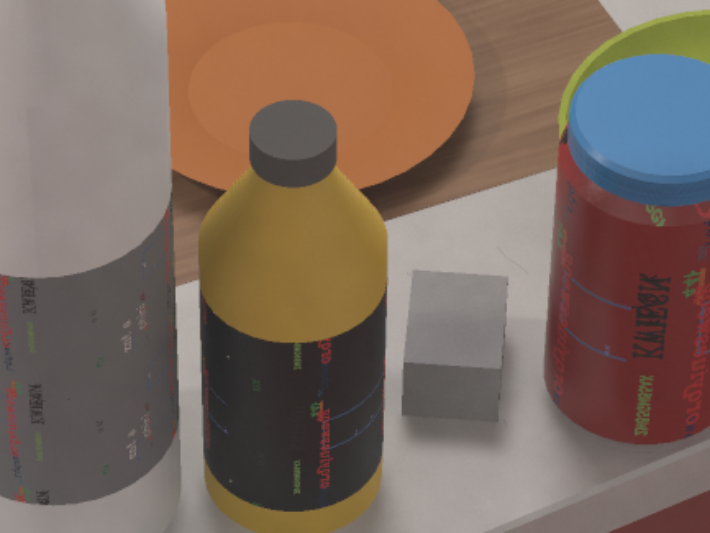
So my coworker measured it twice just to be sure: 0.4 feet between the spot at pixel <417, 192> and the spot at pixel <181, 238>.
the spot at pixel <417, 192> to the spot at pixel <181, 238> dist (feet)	0.4
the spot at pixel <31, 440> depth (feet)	5.2
